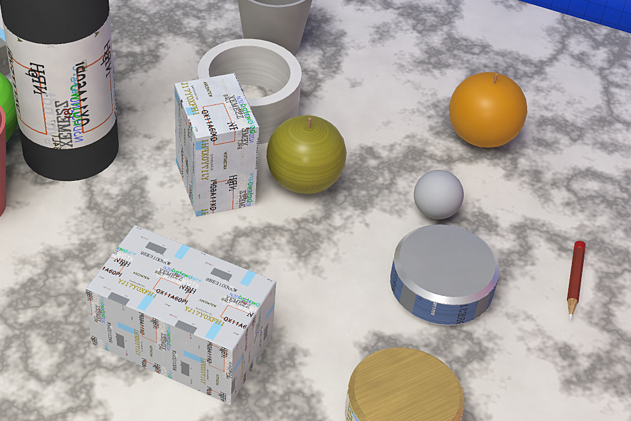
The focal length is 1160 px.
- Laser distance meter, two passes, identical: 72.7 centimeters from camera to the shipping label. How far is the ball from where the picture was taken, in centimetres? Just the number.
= 98.2
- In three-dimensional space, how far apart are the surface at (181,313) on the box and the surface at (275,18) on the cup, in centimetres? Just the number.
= 37.1
